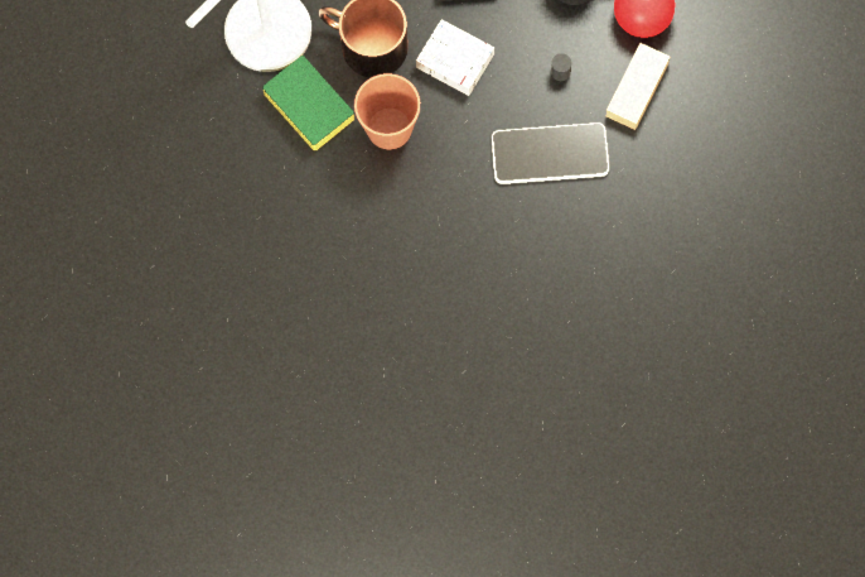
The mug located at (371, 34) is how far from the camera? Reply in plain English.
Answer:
3.74 metres from the camera.
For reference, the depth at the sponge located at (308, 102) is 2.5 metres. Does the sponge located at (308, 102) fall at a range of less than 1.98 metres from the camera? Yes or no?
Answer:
No.
